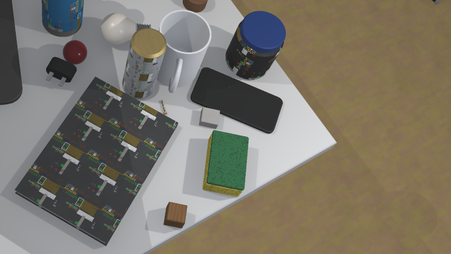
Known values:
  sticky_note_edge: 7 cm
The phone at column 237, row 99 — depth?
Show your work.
True size ≈ 14.7 cm
Opposite edges: (196, 82), (277, 117)
Size in the image = √((277 − 196)² + (117 − 82)²) = 88 px
Focal length ≈ 620 px
Depth = focal length × true size / size in the image = 620 × 14.7 / 88 = 103.6 cm
